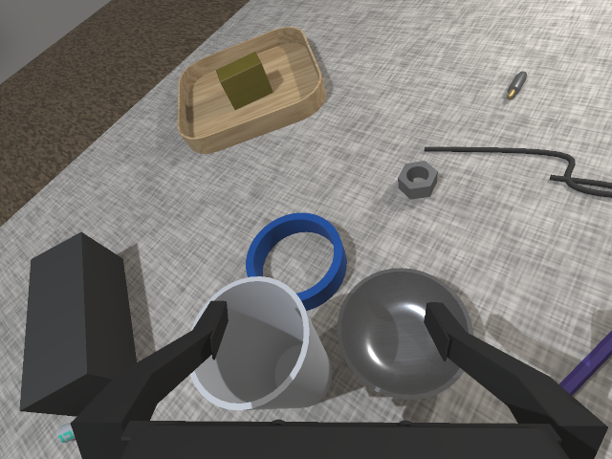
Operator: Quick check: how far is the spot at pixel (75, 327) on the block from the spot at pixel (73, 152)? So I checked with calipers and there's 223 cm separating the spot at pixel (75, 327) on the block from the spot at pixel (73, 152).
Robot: According to the information above, 223 cm.
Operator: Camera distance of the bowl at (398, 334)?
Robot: Depth: 23.3 cm.
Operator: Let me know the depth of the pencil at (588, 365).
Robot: The camera is 19.4 cm from the pencil at (588, 365).
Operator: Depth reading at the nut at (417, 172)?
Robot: It's 29.5 cm away.
